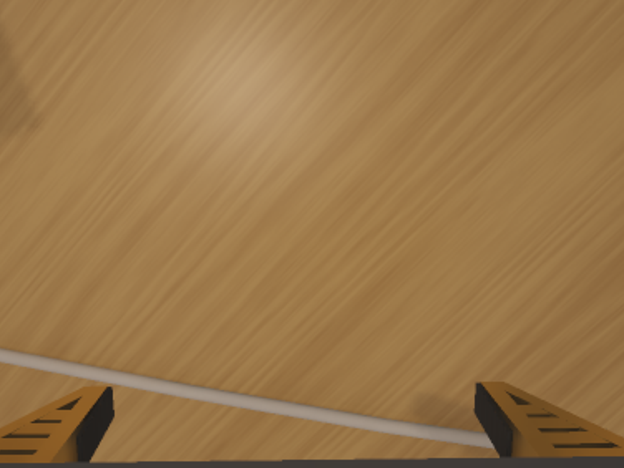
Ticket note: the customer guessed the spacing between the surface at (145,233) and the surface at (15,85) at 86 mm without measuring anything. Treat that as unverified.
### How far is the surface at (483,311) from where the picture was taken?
149 mm

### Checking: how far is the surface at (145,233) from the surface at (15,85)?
47 mm

